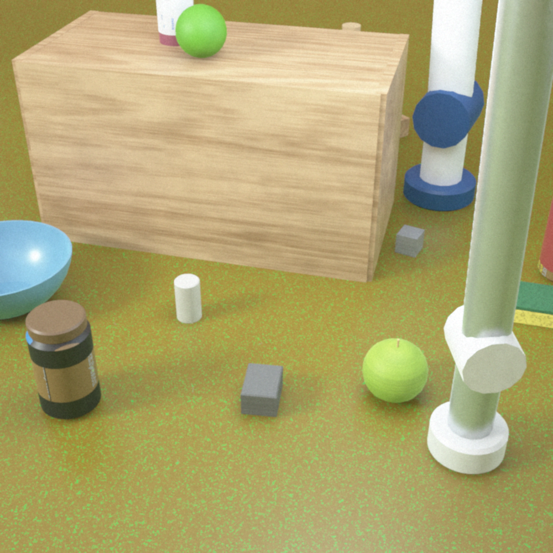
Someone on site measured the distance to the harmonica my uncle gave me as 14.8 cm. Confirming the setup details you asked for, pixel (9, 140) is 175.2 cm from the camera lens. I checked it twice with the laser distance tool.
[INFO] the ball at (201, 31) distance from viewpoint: 119.5 cm.
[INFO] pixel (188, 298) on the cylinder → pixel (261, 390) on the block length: 21.7 cm.
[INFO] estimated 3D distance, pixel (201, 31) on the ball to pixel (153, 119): 15 cm.
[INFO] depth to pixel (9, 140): 175.2 cm.
